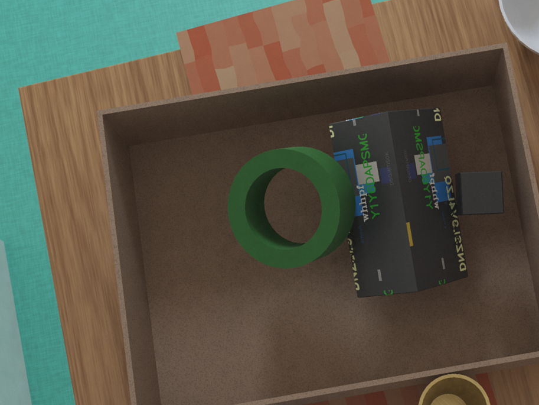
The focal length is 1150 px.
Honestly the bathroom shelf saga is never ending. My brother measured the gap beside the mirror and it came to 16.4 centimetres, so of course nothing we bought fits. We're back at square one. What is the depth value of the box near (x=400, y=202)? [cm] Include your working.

Real span ≈ 16.8 cm
Endpoints: (383, 112), (413, 292)
Span in the image = sqrt((413 - 383)^2 + (292 - 112)^2) = 182 px
Distance from the camera = focal length * real span / span in the image = 1150 * 16.8 / 182 = 106.2 cm
